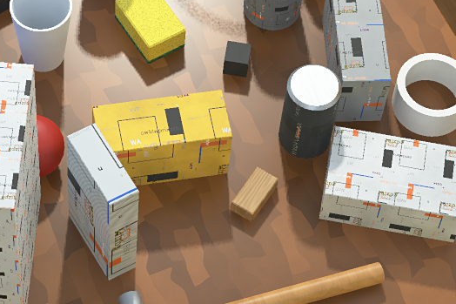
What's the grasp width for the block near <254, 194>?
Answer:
Around 0.1 feet.
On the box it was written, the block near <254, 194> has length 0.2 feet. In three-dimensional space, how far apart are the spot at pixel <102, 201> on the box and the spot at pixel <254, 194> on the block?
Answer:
Around 0.8 feet.
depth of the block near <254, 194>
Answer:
Around 6.6 feet.
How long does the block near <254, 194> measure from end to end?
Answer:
0.2 feet.
